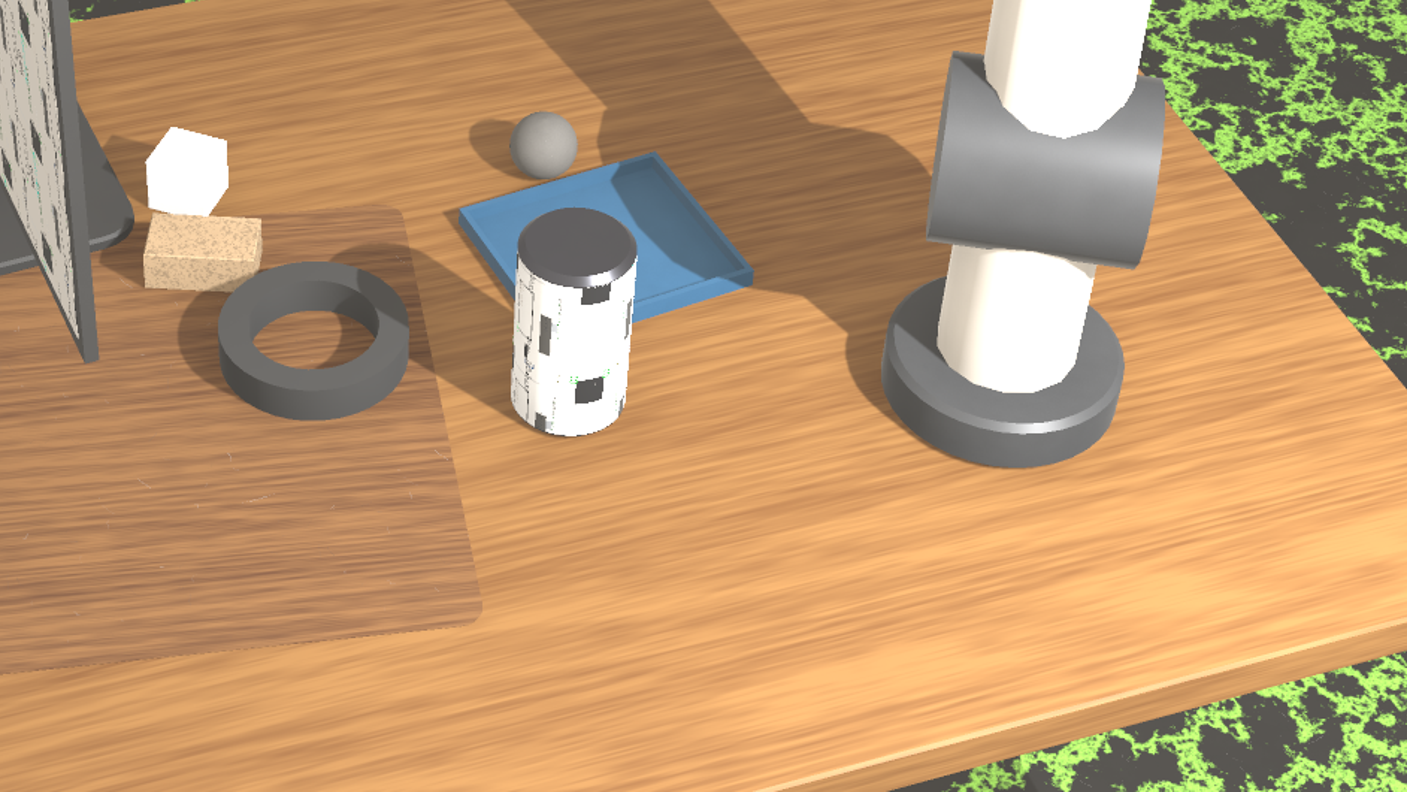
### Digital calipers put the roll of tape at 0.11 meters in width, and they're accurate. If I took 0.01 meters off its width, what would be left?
0.1 meters

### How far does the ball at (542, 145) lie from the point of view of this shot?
1.75 meters

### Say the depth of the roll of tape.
1.59 meters

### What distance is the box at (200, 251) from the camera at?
1.67 meters

